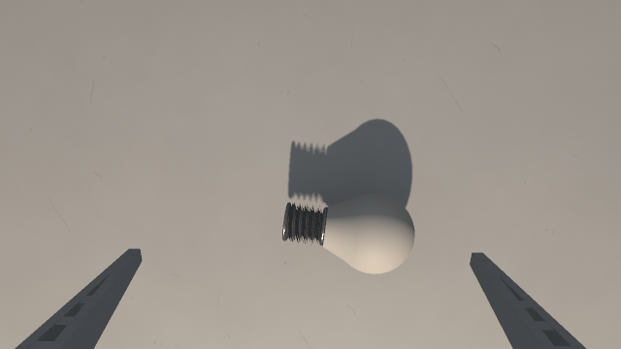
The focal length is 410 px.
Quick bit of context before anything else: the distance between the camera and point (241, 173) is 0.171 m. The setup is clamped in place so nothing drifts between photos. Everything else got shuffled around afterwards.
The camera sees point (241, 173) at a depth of 0.171 m.
